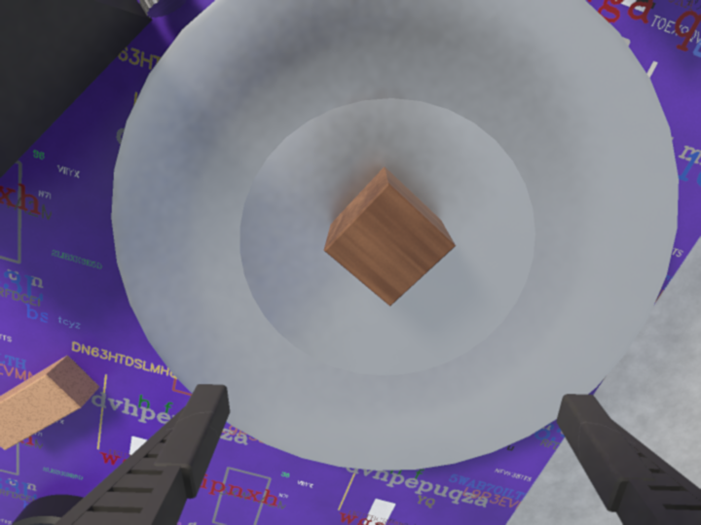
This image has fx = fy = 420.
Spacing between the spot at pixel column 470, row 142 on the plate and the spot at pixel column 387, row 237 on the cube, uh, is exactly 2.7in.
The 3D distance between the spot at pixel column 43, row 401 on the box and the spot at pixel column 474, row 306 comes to 10.5in.
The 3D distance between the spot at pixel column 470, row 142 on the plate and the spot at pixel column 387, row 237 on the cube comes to 2.7in.
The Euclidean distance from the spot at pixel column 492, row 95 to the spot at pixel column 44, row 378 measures 11.5in.
